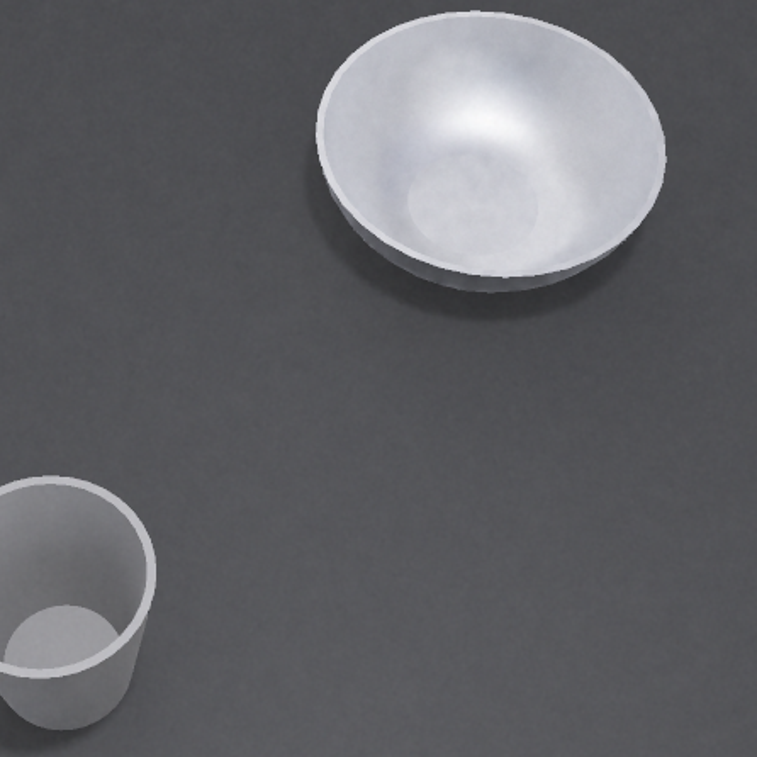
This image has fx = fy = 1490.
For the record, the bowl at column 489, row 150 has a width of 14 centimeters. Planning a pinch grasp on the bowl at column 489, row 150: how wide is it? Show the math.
True span = 14.0 cm, as given
There's nothing to calculate: the width is 14.0 cm.
